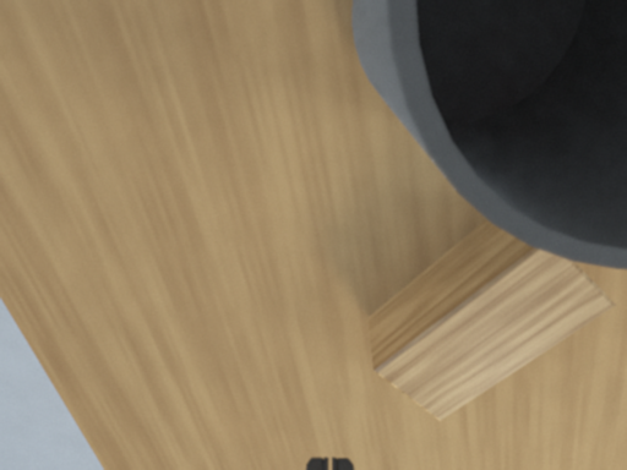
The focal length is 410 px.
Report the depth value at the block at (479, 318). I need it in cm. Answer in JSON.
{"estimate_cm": 14.1}
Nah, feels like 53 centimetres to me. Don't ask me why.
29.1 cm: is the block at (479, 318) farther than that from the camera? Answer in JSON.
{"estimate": false}
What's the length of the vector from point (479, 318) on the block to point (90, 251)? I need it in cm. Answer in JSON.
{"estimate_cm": 15.8}
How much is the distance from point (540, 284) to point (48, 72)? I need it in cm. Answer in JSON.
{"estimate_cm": 18.4}
